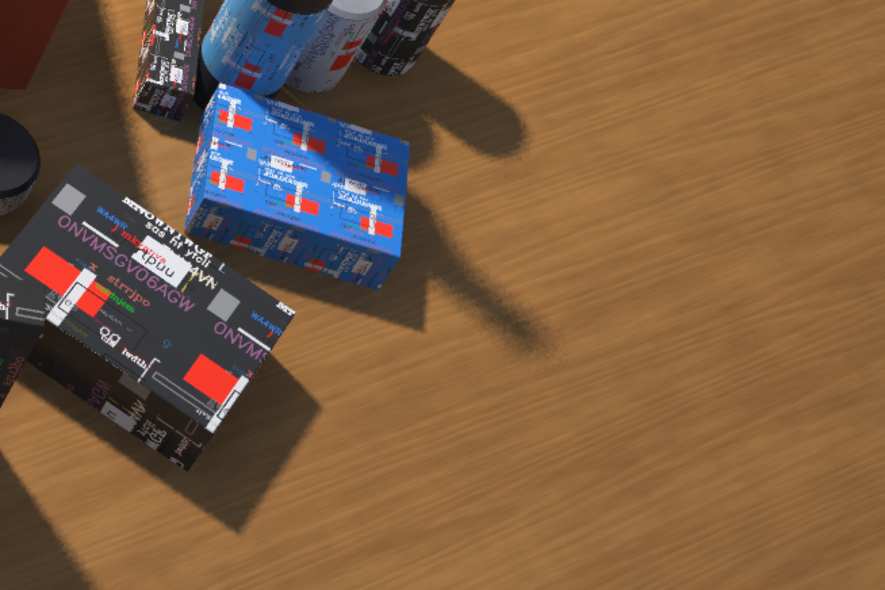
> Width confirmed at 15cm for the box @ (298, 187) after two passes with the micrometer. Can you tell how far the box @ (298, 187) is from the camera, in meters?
2.04
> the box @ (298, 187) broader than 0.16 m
no
